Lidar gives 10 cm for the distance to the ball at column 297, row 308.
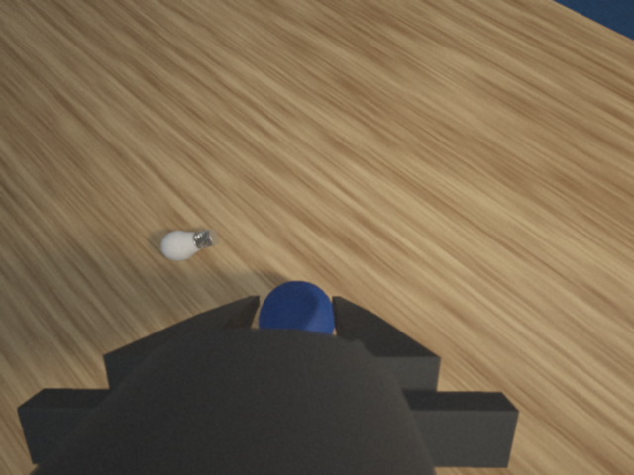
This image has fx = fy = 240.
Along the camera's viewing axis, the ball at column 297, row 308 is 10 cm out.
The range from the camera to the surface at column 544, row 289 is 12 cm.
